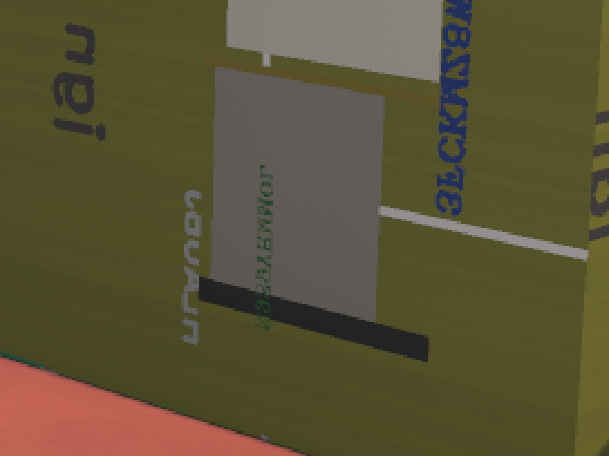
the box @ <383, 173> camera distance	27 centimeters.
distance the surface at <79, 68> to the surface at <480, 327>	8 centimeters.
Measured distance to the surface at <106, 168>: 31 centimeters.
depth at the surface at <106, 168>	31 centimeters.
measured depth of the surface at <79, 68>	31 centimeters.
